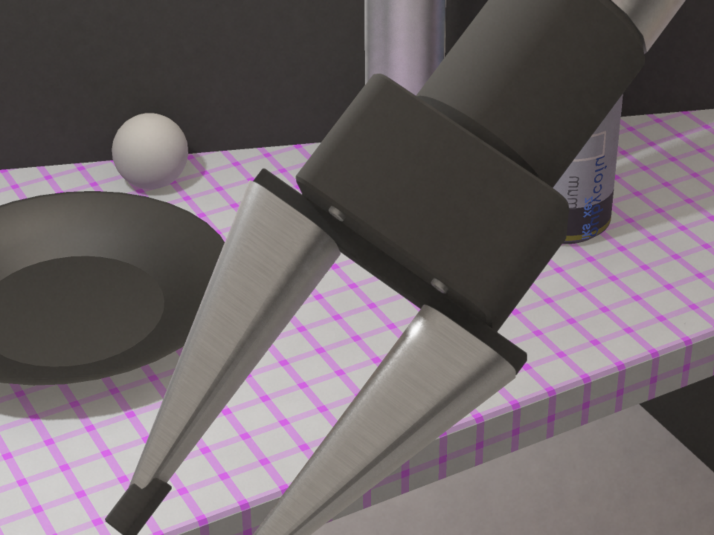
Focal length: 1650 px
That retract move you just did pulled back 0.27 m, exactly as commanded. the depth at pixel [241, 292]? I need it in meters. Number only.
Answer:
0.445
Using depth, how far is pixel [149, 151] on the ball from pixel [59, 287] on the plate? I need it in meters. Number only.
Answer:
0.103
